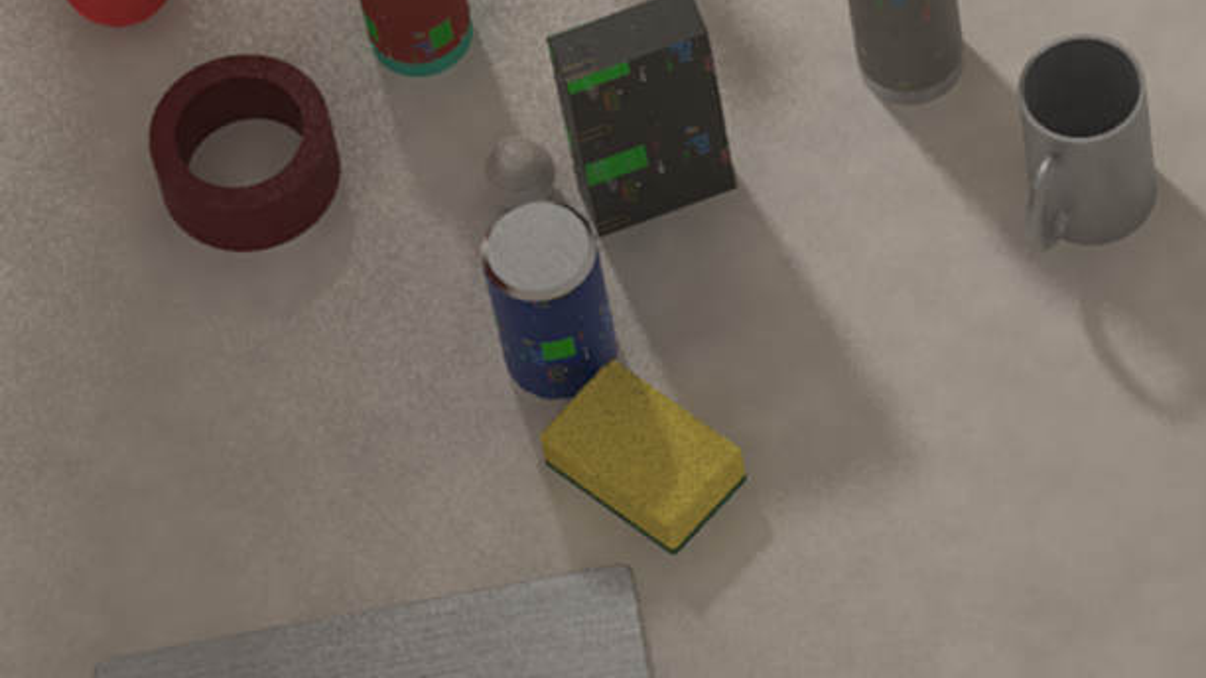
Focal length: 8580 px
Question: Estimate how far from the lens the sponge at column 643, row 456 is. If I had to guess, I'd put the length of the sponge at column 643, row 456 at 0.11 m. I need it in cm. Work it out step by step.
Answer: Actual size ≈ 10.5 cm
Endpoints: (570, 404), (717, 510)
Apparent size = sqrt((717 - 570)^2 + (510 - 404)^2) = 181 px
Distance from the camera = focal length * actual size / apparent size = 8580 * 10.5 / 181 = 497.7 cm
